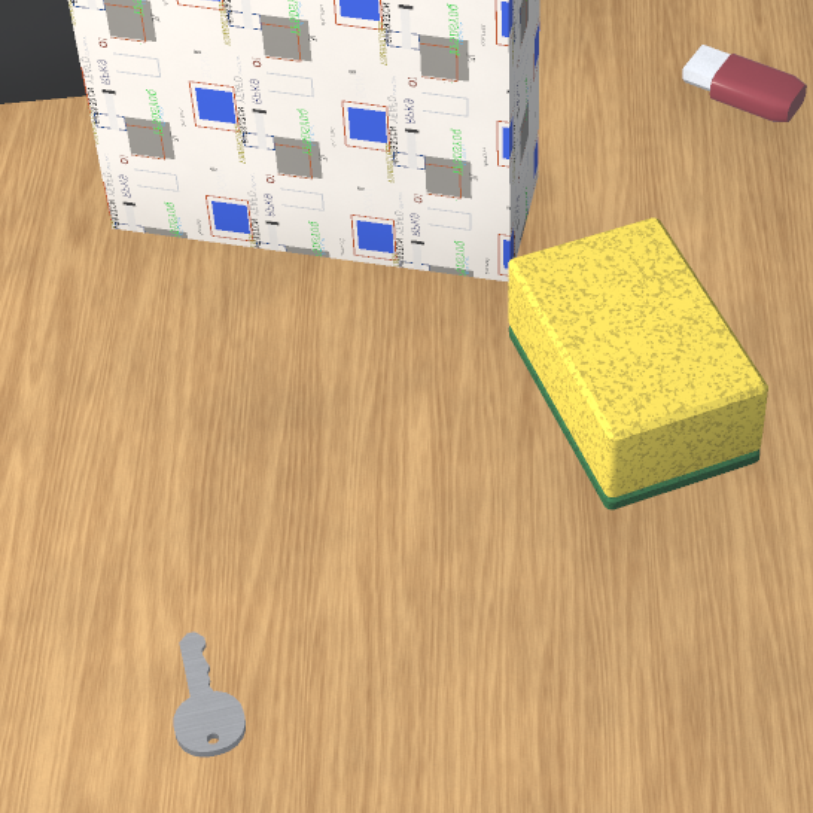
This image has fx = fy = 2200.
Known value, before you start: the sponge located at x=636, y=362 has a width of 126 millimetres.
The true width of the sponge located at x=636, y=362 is 126 millimetres.
